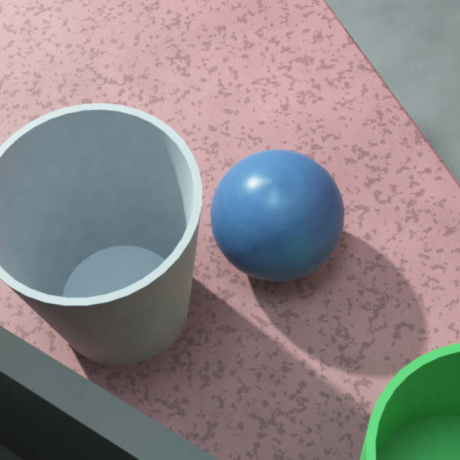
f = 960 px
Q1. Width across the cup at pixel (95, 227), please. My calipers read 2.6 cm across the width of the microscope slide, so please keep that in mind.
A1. 9.9 cm

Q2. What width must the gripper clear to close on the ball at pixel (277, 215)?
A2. 5.5 cm

